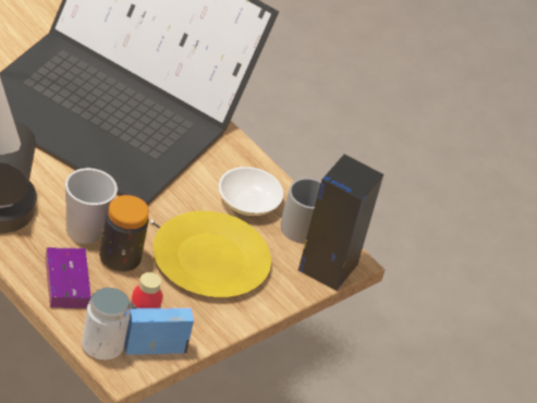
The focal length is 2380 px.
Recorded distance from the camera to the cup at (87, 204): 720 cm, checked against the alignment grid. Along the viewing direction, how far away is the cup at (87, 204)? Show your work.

Depth ~ 720.0 cm (given)
Answer: 720.0 cm
